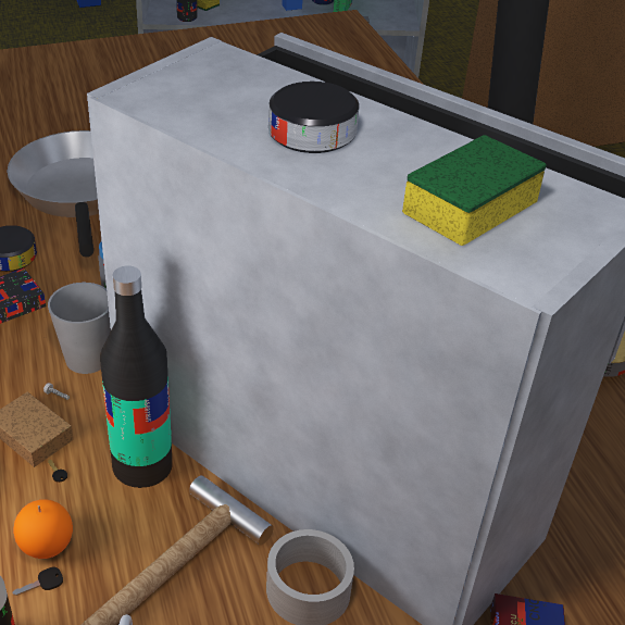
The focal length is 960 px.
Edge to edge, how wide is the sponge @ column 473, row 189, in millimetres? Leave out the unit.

75

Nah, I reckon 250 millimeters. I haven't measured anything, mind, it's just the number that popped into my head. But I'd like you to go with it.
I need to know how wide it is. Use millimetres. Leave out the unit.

75

